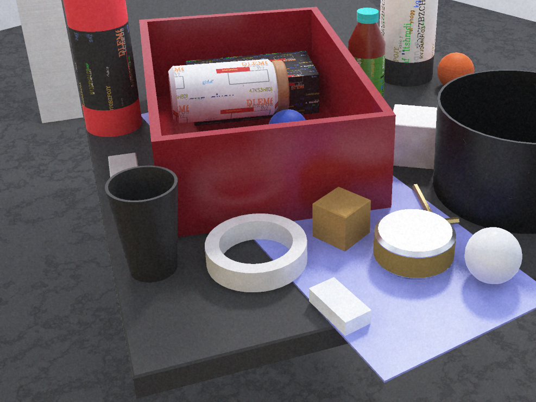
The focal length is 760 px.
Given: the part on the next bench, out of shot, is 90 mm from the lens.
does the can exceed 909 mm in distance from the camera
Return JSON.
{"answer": false}
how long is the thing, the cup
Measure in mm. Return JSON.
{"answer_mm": 116}
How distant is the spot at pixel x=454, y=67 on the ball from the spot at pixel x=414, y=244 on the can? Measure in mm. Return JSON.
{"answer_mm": 457}
